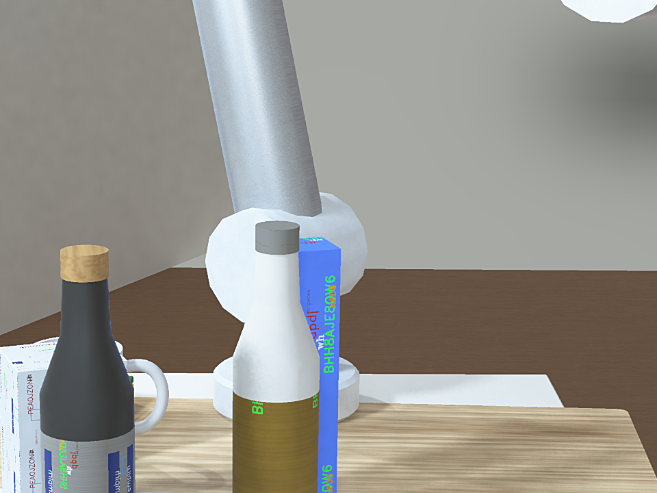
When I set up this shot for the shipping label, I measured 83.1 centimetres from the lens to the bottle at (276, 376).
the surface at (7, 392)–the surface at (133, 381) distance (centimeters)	23.5
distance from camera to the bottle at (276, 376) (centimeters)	83.1
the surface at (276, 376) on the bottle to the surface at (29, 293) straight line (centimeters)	310.3
